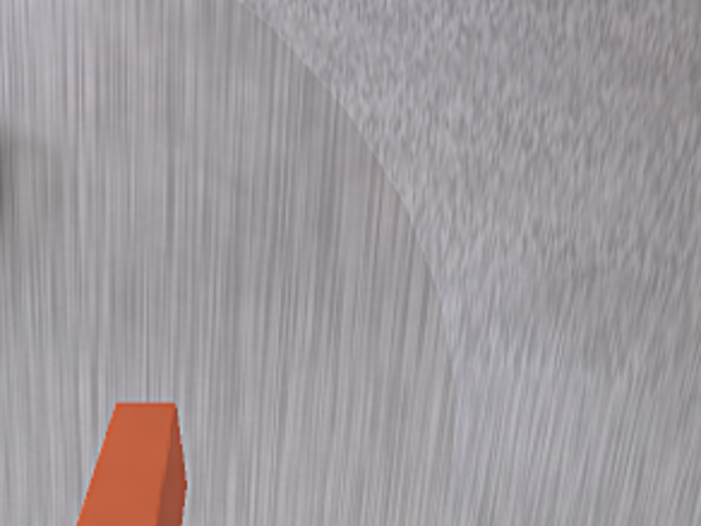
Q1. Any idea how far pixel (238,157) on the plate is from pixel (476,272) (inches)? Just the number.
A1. 1.1

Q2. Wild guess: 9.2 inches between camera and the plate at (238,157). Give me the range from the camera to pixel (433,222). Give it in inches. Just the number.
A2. 5.6

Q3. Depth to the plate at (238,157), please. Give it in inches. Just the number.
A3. 5.5

